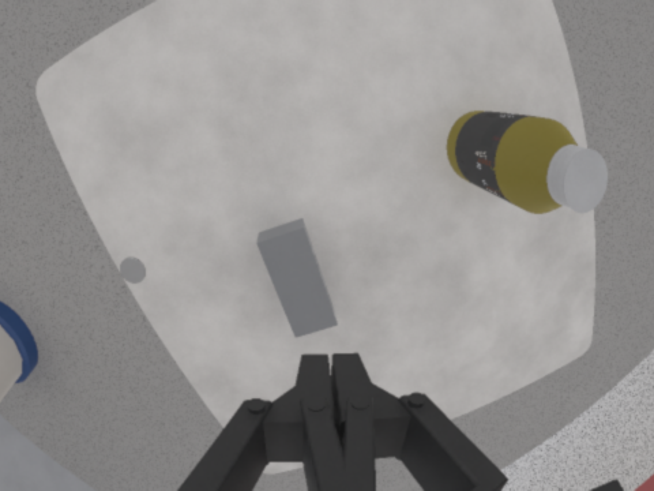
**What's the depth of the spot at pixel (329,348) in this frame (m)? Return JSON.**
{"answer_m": 0.298}

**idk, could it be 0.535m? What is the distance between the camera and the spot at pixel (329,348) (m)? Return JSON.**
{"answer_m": 0.298}

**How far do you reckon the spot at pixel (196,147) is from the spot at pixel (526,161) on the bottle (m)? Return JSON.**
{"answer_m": 0.195}

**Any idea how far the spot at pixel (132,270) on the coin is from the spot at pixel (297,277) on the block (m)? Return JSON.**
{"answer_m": 0.124}

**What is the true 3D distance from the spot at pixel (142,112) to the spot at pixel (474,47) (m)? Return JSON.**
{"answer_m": 0.229}

